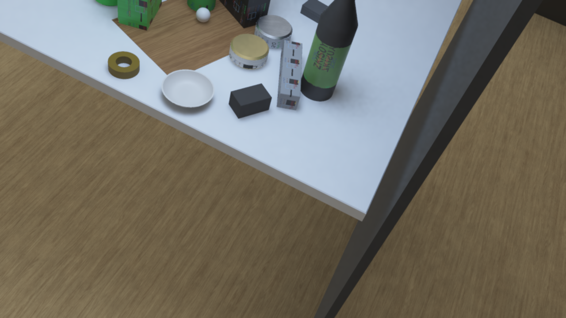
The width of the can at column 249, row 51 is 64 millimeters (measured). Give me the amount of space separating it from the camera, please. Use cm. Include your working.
Real size = 6.4 cm (given)
Edge pixels: (230, 47), (267, 55)
Size in pixels = √((267 - 230)² + (55 - 47)²) = 38 px
Focal length ≈ 570 px
Depth = focal length × real size / size in pixels = 570 × 6.4 / 38 = 96.0 cm
